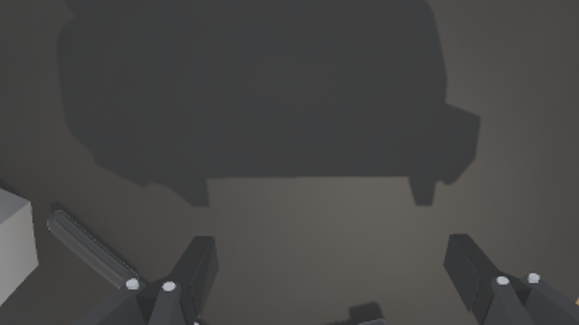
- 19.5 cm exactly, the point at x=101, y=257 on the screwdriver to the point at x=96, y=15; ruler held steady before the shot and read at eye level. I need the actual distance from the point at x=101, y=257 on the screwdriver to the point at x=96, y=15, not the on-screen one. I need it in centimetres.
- 19.5 cm
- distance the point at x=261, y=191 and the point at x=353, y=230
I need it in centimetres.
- approx. 7.6 cm
